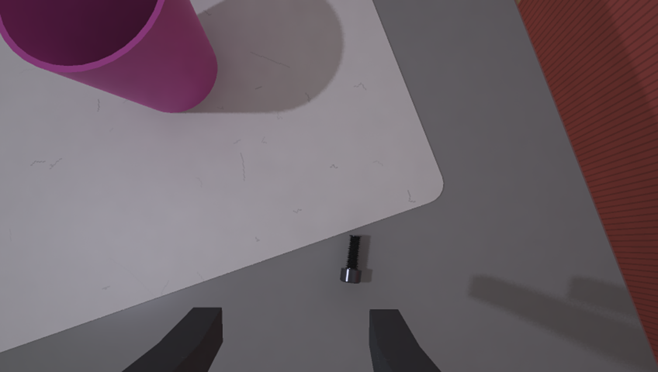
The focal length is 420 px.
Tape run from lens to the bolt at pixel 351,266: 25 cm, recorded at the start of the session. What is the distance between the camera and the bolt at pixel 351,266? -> 25 cm
